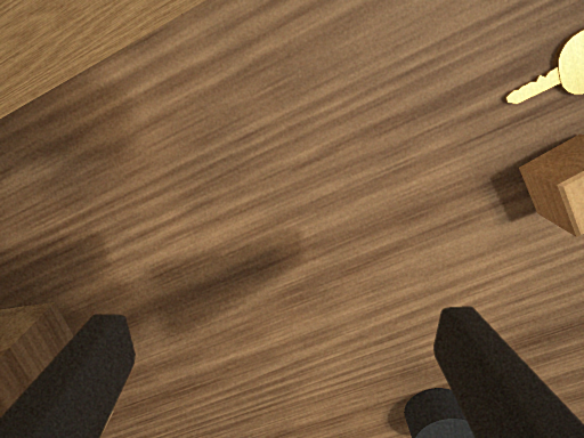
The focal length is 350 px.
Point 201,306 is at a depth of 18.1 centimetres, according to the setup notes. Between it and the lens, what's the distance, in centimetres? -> 18.1 centimetres
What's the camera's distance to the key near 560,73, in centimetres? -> 13.3 centimetres
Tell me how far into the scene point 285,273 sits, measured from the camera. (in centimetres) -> 17.3 centimetres
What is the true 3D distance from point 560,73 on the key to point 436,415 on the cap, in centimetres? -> 17.5 centimetres
